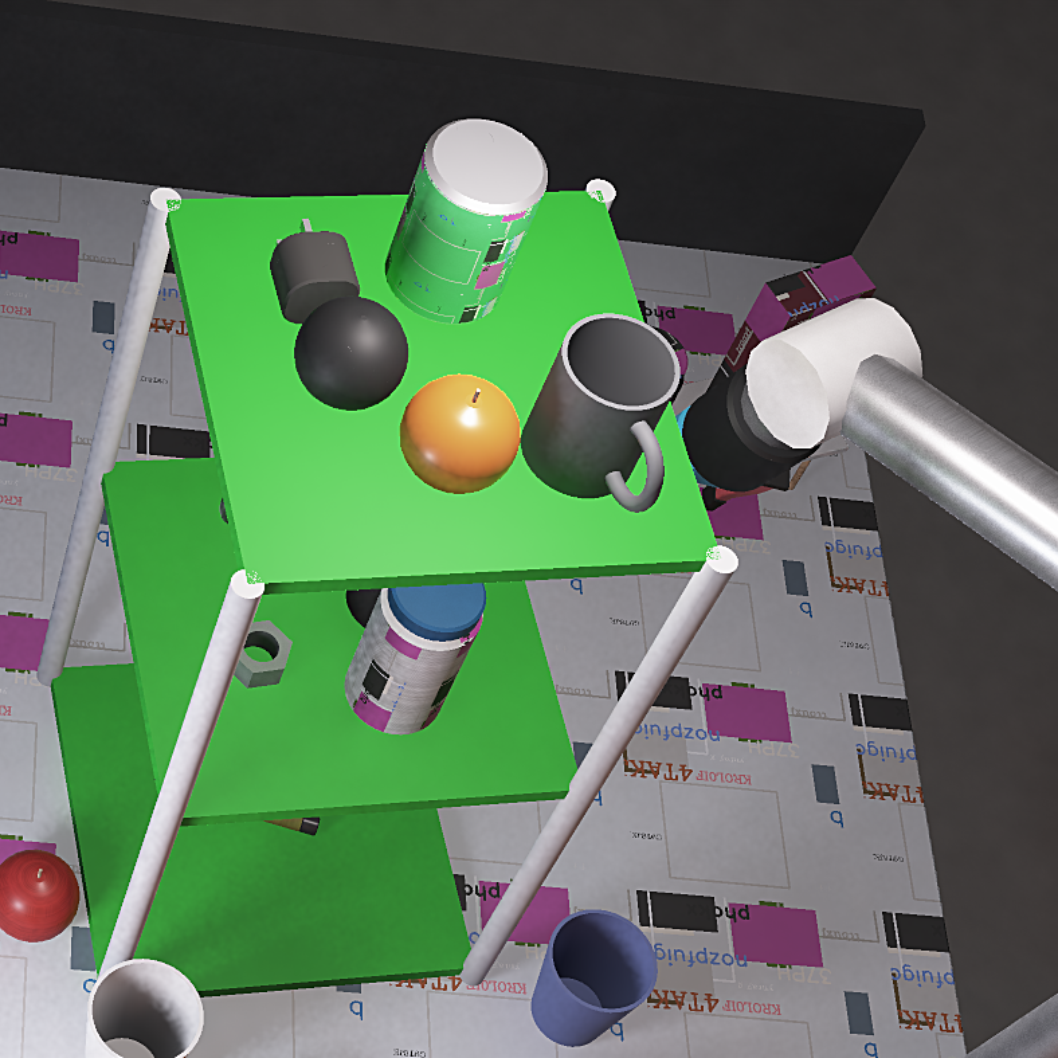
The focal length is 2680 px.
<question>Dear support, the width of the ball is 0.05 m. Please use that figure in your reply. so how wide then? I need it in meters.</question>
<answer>0.05 m</answer>
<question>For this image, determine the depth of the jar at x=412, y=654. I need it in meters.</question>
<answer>1.32 m</answer>
